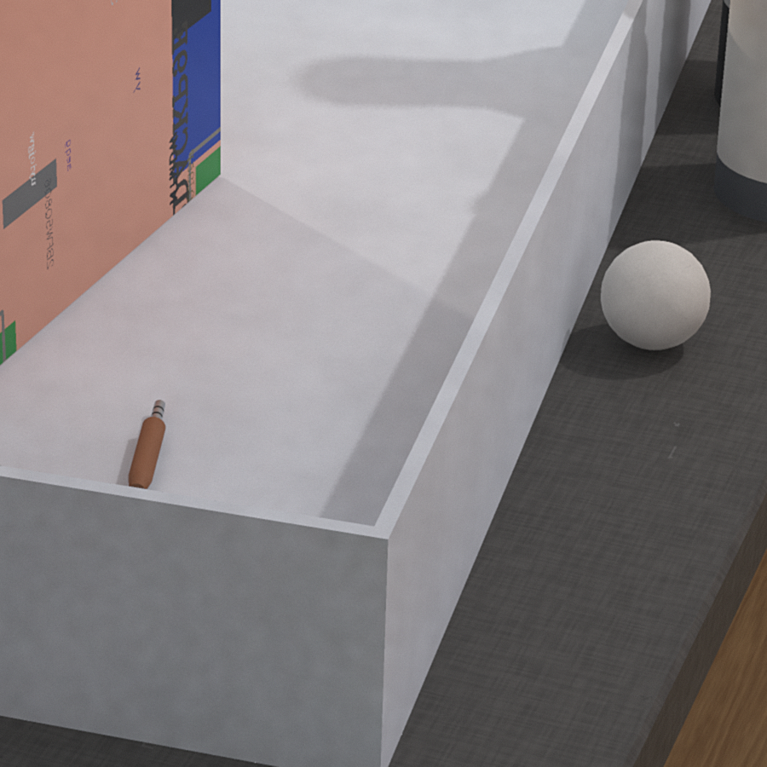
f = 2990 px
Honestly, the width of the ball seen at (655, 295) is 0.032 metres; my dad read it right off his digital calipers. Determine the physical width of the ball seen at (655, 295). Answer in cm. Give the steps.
Real size ≈ 3.2 cm (as stated)
So the width is 3.2 cm.
